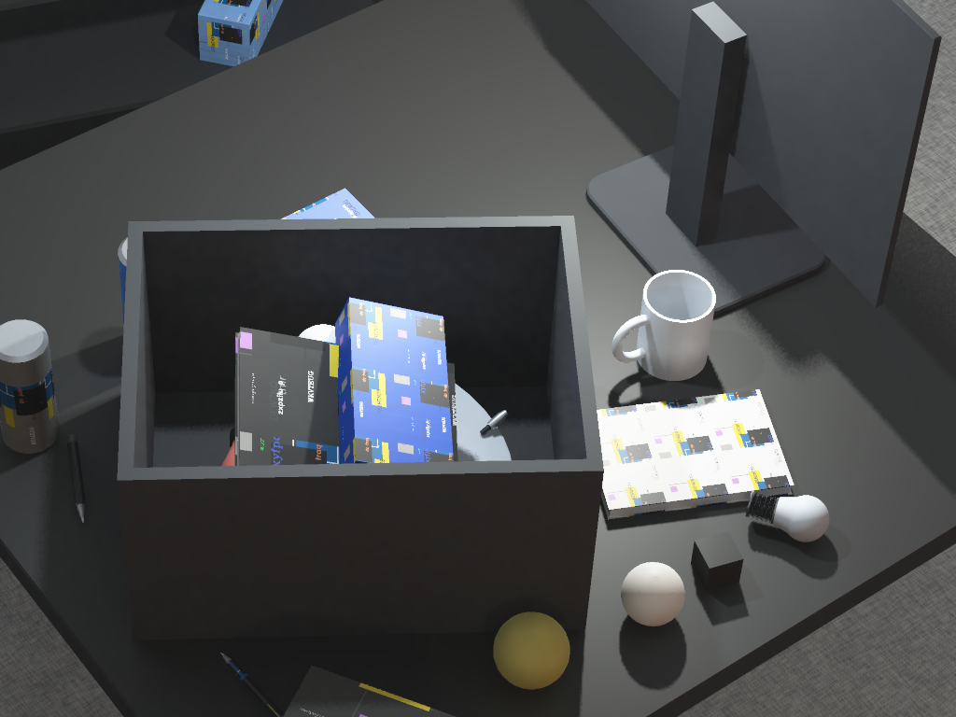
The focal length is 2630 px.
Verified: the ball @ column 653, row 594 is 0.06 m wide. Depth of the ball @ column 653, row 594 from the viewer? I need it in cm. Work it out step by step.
Real span ≈ 6.0 cm, as given
Edges: (630, 571), (675, 616)
Span in pixels = √((675 - 630)² + (616 - 571)²) = 64 px
Distance from the camera = focal length · real span / span in pixels = 2630 · 6.0 / 64 = 246.6 cm
